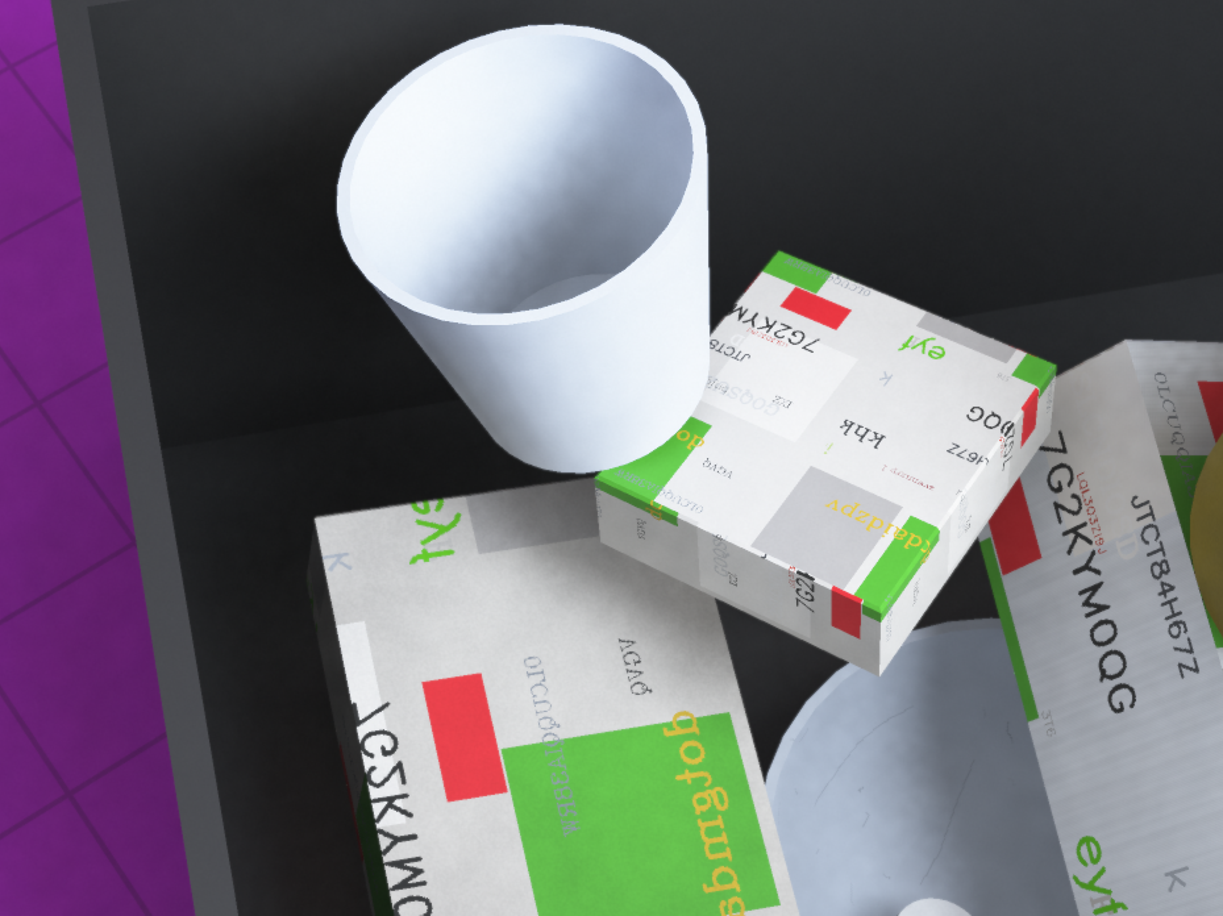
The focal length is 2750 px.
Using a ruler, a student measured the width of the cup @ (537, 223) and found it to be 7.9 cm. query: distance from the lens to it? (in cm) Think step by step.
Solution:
True size ~ 7.9 cm (as stated)
Endpoints: (349, 251), (708, 247)
Size in the image = sqrt((708 - 349)**2 + (251 - 247)**2) = 359 px
Depth = focal length * true size / size in the image = 2750 * 7.9 / 359 = 60.5 cm
